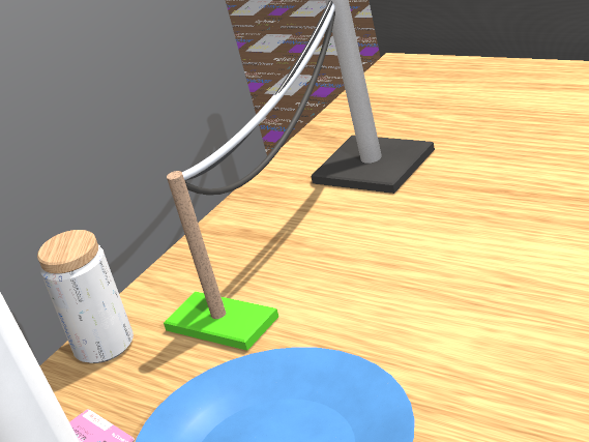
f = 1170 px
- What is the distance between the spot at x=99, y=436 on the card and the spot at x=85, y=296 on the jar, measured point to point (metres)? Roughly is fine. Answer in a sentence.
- The distance from the spot at x=99, y=436 on the card to the spot at x=85, y=296 on the jar is 0.15 m.
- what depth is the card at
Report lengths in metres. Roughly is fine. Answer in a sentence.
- In camera coordinates, the card has a depth of 1.19 m.
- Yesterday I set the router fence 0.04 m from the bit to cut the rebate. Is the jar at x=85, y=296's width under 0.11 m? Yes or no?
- yes
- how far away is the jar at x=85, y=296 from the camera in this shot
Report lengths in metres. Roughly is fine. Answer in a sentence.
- In camera coordinates, the jar at x=85, y=296 has a depth of 1.25 m.
